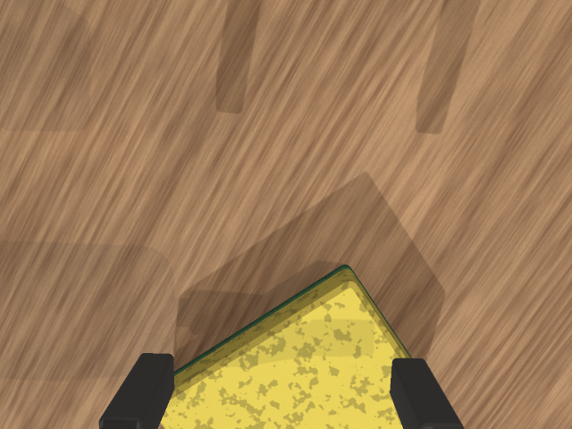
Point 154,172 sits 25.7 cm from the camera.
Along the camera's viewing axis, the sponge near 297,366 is 23.1 cm out.
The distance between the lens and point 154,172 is 25.7 cm.
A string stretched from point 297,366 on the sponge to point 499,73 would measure 19 cm.
